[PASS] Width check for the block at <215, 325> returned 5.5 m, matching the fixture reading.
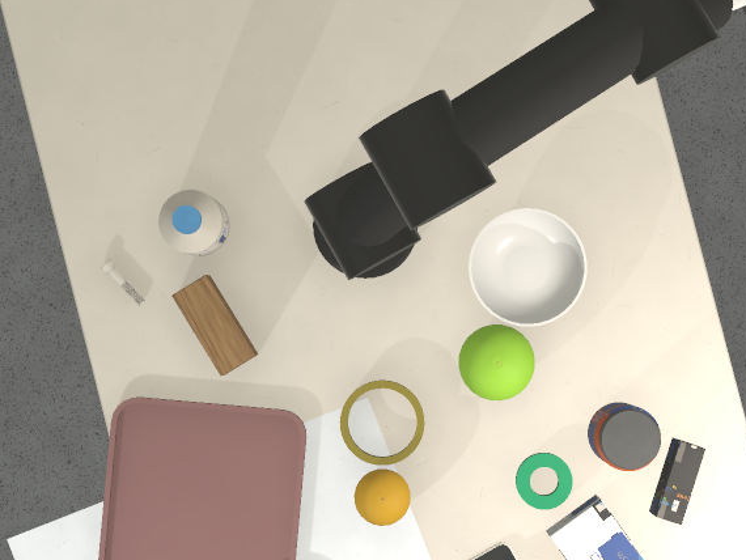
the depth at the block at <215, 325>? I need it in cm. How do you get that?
5.5 m can't be right, so I'll go by the picture.
True size ≈ 4.5 cm
Edge pixels: (196, 336), (232, 314)
Apparent size = √((232 − 196)² + (336 − 314)²) = 42 px
Focal length ≈ 2240 px
Depth = focal length × true size / apparent size = 2240 × 4.5 / 42 = 240.0 cm
